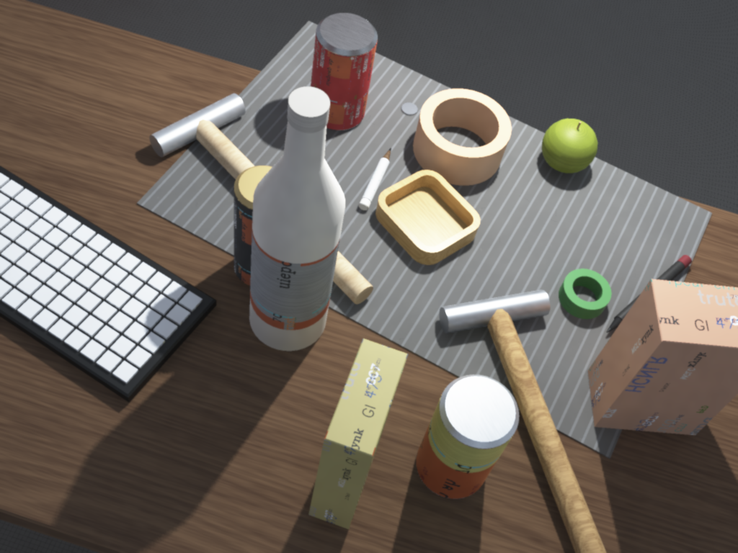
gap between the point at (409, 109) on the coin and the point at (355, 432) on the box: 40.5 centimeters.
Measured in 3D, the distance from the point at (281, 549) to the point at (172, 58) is 46.6 centimeters.
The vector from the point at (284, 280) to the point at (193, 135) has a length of 22.7 centimeters.
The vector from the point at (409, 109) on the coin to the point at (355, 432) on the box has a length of 40.5 centimeters.
